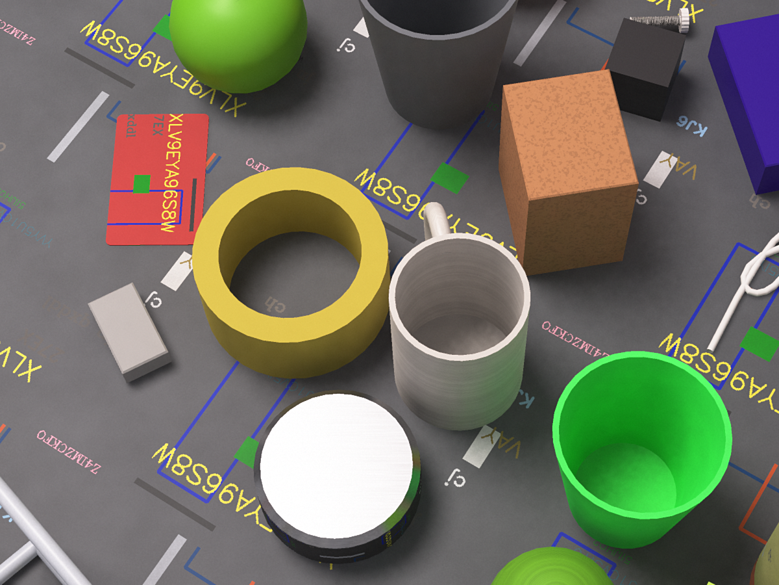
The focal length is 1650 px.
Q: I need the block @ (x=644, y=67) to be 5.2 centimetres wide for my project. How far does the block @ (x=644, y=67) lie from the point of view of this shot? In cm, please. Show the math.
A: Real span ≈ 3.9 cm
Edges: (608, 59), (675, 79)
Span in the image = √((675 − 608)² + (79 − 59)²) = 70 px
Distance = focal length × real span / span in the image = 1650 × 3.9 / 70 = 91.9 cm
